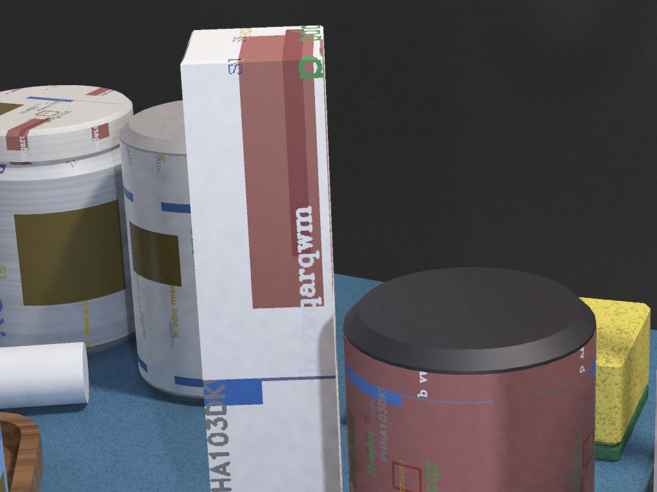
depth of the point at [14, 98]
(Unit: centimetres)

74.6 centimetres.

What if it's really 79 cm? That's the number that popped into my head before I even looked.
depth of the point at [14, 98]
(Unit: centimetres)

74.6 centimetres.

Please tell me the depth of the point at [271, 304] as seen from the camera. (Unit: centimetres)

49 centimetres.

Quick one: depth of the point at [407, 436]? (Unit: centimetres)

42.4 centimetres.

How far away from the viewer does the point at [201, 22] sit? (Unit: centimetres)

97.7 centimetres.

